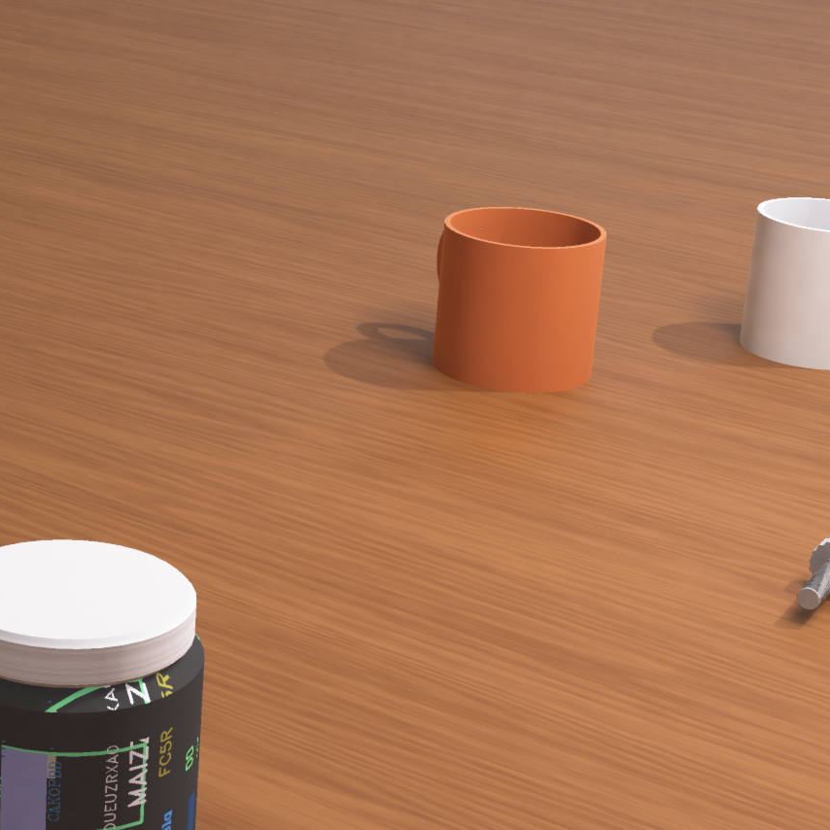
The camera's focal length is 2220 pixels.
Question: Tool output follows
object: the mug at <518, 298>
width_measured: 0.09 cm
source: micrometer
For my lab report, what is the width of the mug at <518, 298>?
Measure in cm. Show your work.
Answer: 0.09 cm can't be right, so I'll go by the picture.
Depth ≈ 120.5 cm
Opposite edges: (438, 291), (598, 308)
Apparent span = sqrt((598 - 438)^2 + (308 - 291)^2) = 161 px
Physical span = depth * apparent span / focal length = 120.5 * 161 / 2220 = 8.7 cm
